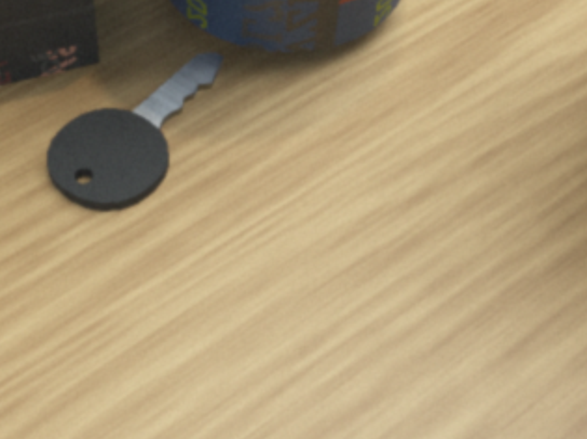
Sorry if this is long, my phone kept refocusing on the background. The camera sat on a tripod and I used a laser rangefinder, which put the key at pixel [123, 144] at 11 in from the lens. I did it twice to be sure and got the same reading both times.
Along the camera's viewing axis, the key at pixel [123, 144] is 11 in out.
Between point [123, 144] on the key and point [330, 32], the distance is 2.3 in.
